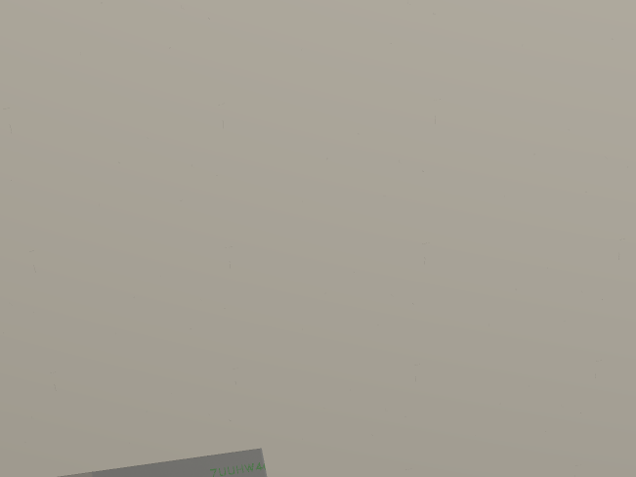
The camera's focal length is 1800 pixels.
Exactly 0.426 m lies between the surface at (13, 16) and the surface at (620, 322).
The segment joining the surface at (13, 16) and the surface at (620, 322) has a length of 0.426 m.
